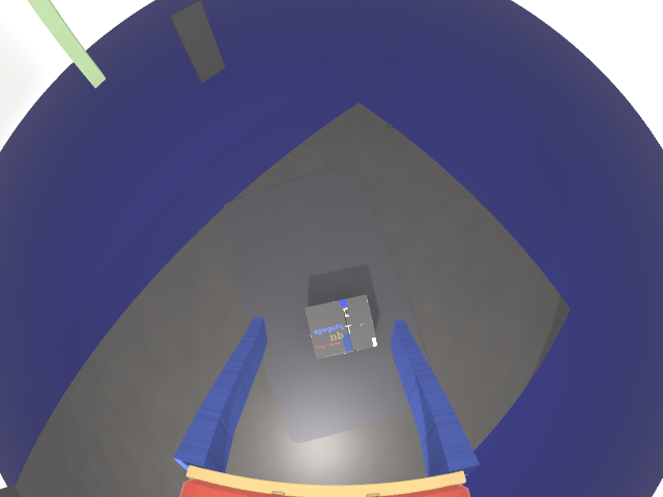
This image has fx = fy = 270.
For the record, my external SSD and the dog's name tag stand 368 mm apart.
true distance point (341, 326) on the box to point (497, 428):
1166 mm
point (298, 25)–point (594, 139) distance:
2532 mm
